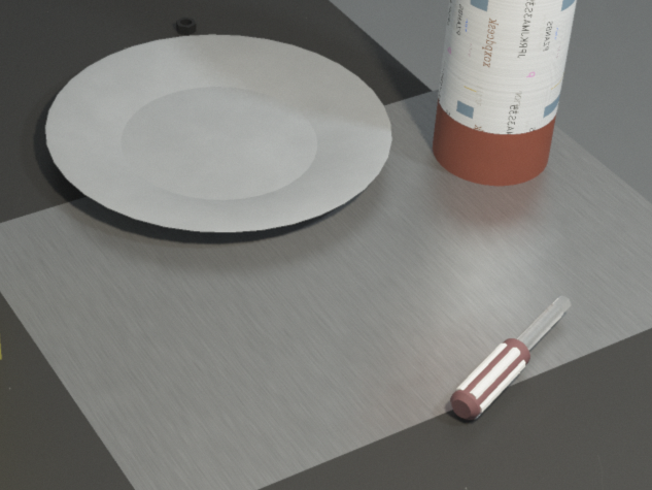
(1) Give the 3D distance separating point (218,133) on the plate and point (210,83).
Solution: 58 millimetres
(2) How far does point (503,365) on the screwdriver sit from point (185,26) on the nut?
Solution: 403 millimetres
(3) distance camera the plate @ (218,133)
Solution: 1038 millimetres
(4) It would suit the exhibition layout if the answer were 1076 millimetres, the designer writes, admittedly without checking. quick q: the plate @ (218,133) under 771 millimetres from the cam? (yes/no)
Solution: no
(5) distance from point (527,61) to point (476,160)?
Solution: 78 millimetres
